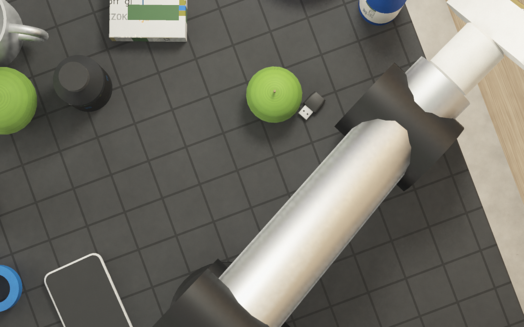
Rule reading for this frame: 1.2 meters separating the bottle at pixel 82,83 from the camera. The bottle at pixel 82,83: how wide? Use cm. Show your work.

Distance = 120.0 cm (given)
Endpoints: (67, 103), (97, 63)
Size in pixels = √((97 − 67)² + (103 − 63)²) = 50 px
Focal length ≈ 1190 px
Physical size = distance × size in pixels / focal length = 120.0 × 50 / 1190 = 5.0 cm
